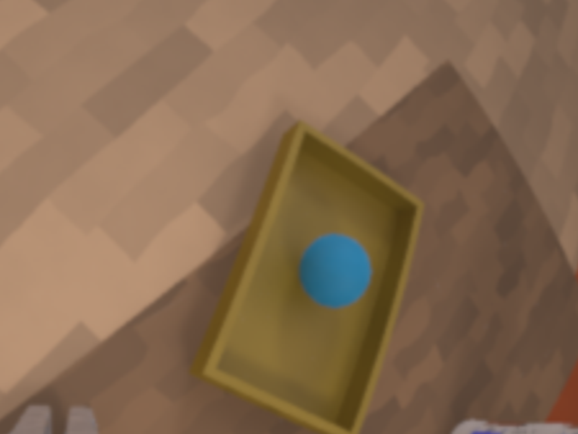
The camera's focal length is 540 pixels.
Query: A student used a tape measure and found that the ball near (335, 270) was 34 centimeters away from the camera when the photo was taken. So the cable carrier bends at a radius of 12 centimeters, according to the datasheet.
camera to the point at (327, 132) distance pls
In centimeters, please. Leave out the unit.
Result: 43.1
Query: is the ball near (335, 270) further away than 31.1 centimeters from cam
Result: yes
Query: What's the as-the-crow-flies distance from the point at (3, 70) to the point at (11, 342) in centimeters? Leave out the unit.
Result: 18.2
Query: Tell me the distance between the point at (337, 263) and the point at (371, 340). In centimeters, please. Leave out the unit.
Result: 7.8
